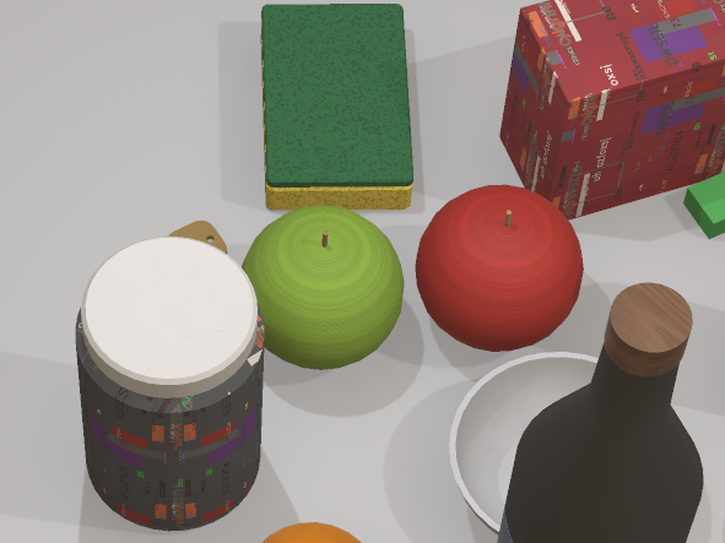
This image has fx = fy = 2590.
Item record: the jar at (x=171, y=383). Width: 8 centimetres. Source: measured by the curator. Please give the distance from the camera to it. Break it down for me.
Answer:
Physical size = 8.0 cm (your figure)
Endpoints: (80, 383), (261, 383)
Size in the image = 261 - 80 = 181 px
Distance = focal length × physical size / size in the image = 2590 × 8.0 / 181 = 114.5 cm
